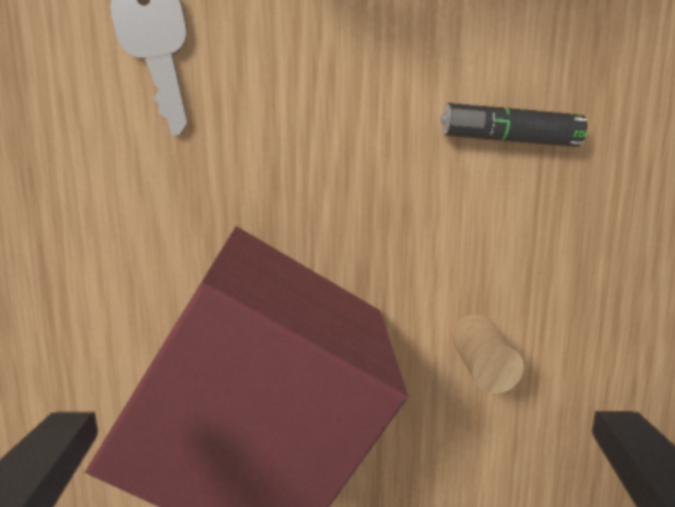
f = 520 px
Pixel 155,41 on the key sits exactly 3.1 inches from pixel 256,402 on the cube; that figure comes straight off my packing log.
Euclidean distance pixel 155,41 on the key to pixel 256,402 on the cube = 3.1 inches
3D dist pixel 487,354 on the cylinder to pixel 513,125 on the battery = 2.1 inches
